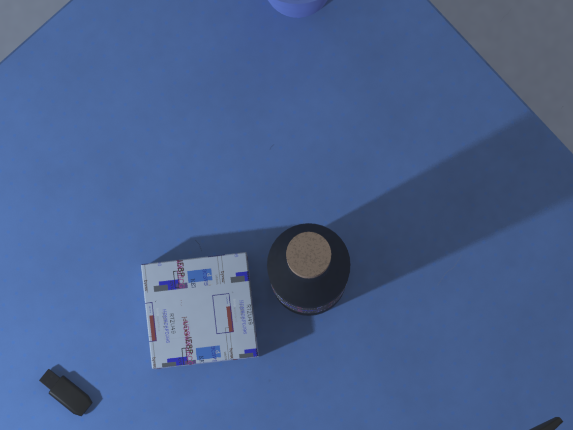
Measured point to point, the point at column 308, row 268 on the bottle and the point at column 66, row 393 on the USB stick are 30.4 cm apart.
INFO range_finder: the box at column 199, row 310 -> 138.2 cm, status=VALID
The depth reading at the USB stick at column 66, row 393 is 139.6 cm.
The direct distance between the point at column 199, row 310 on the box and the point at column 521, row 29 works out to 103.8 cm.
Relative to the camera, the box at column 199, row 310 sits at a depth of 138.2 cm.
